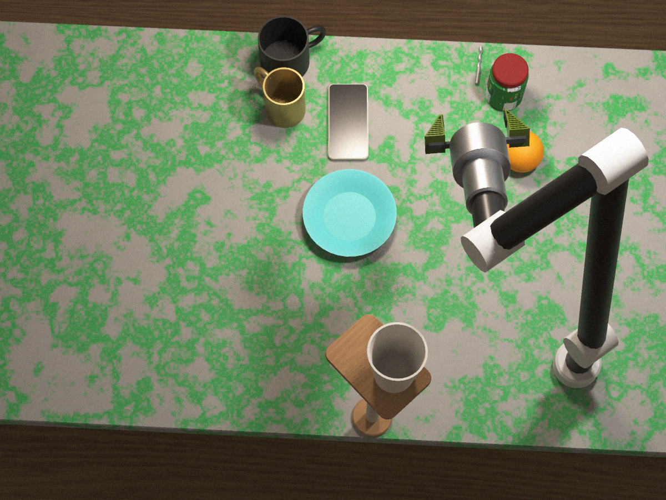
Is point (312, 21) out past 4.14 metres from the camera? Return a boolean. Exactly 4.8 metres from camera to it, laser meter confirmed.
true

